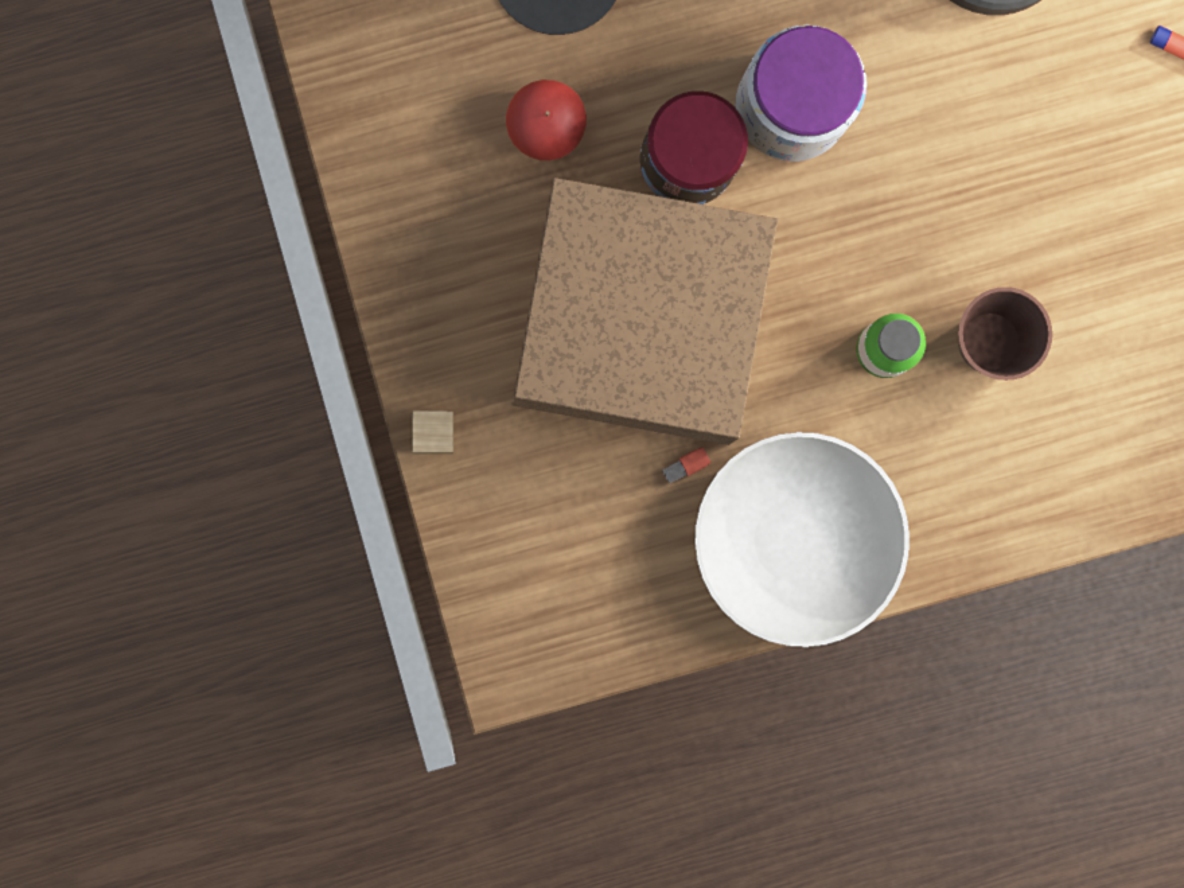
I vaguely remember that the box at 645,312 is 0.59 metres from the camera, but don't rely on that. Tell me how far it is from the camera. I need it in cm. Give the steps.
Real size ~ 16.6 cm
Edge pixels: (533, 291), (756, 332)
Apparent size = sqrt((756 - 533)**2 + (332 - 291)**2) = 227 px
Focal length ~ 3640 px
Distance = focal length * real size / apparent size = 3640 * 16.6 / 227 = 266.2 cm
